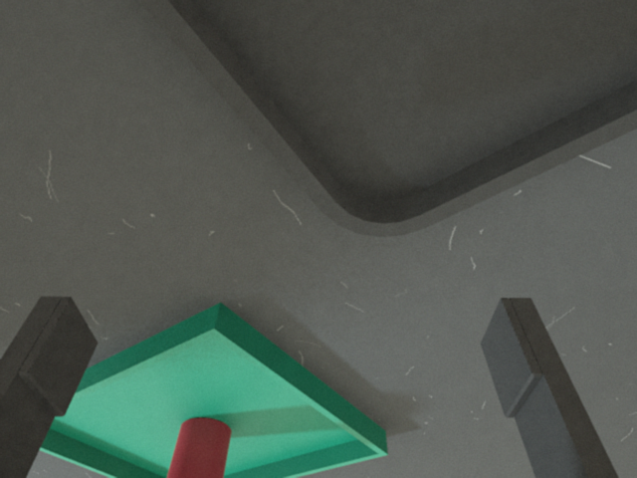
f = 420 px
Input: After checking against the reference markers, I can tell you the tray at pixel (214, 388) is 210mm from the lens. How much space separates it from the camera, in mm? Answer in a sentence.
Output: The camera is separated from the tray at pixel (214, 388) by 210mm.
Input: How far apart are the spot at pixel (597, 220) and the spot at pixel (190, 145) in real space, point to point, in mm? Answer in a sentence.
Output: The distance from the spot at pixel (597, 220) to the spot at pixel (190, 145) is 131mm.
